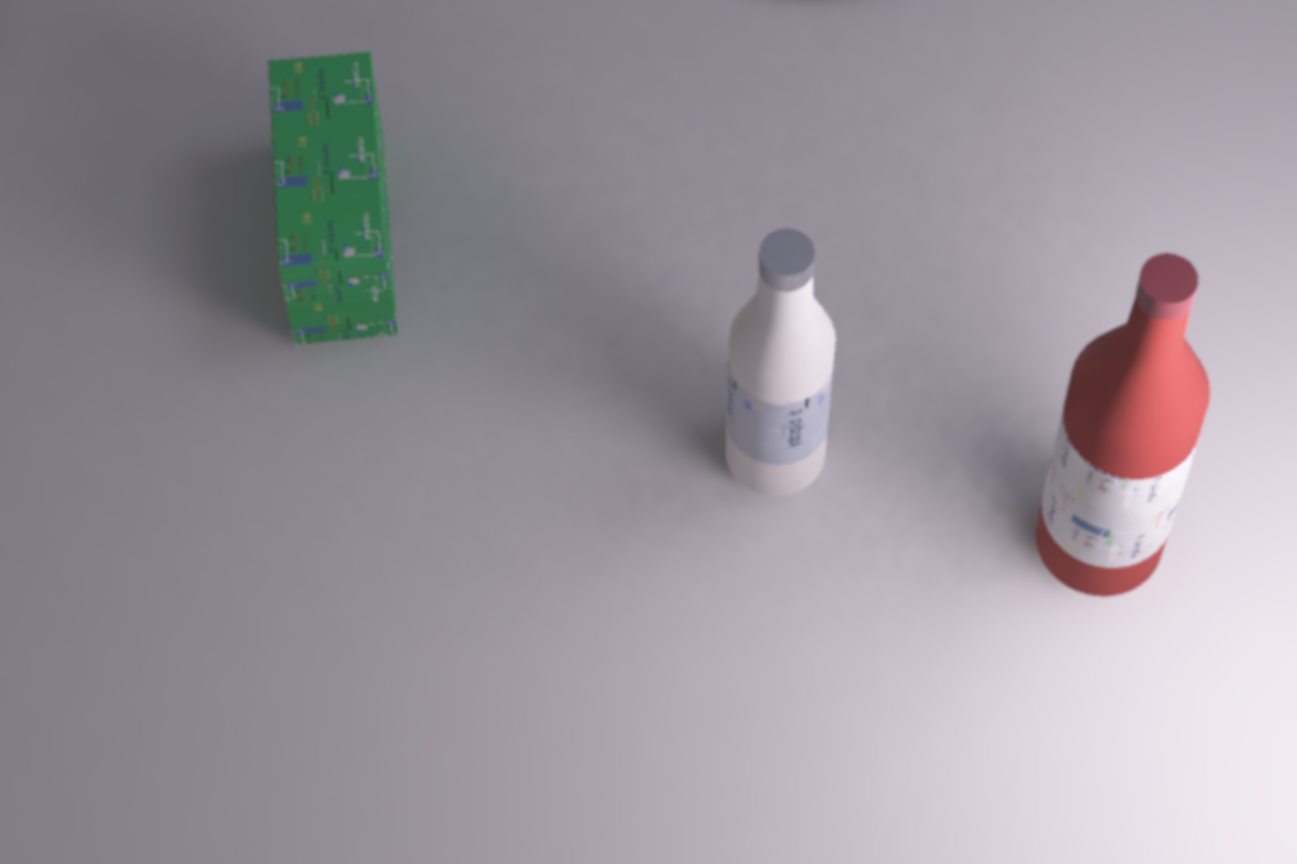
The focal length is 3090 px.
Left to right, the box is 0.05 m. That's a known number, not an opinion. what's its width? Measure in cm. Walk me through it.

True span ~ 5.0 cm (given)
No estimate is needed, so the answer is 5.0 cm.
